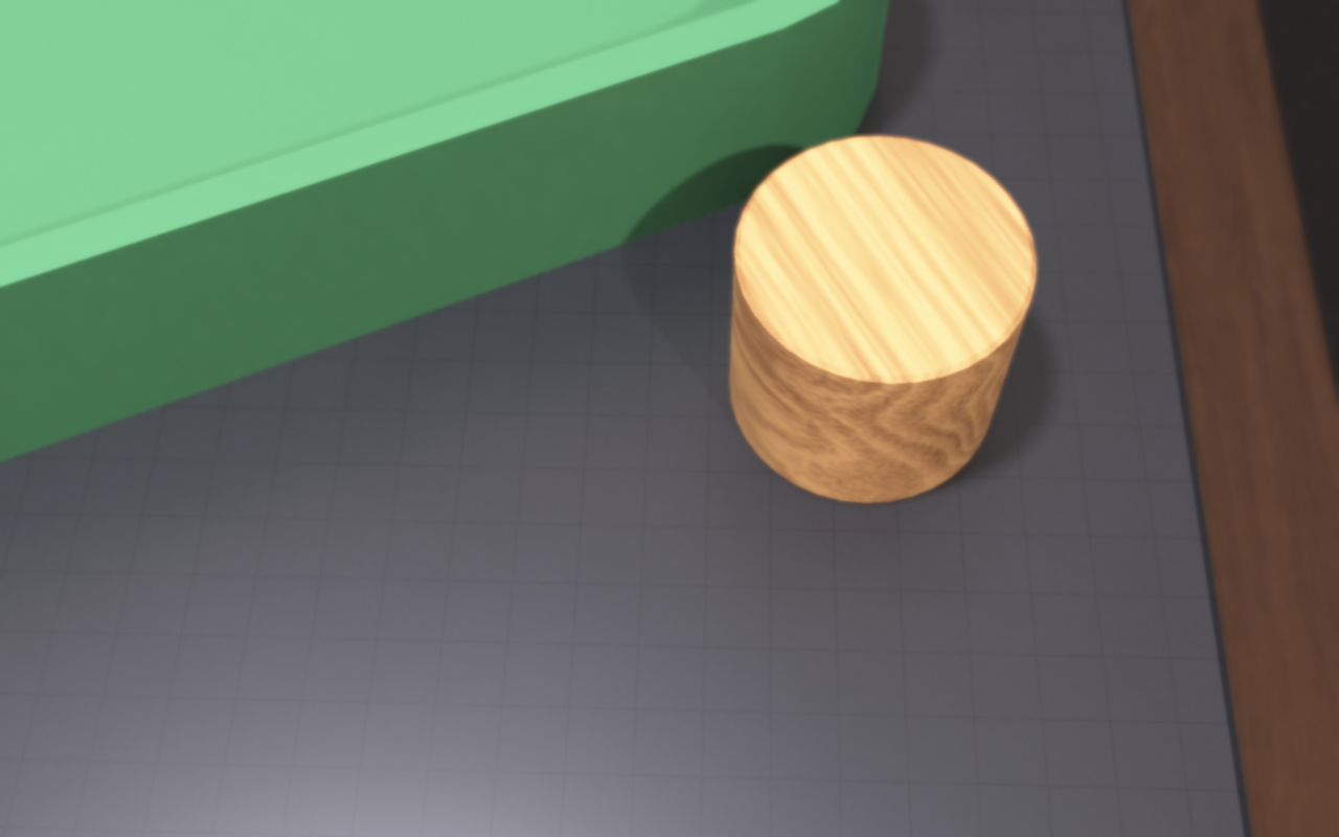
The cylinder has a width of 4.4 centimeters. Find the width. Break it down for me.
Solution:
Real size ≈ 4.4 cm (your figure)
No estimate is needed, so the answer is 4.4 cm.
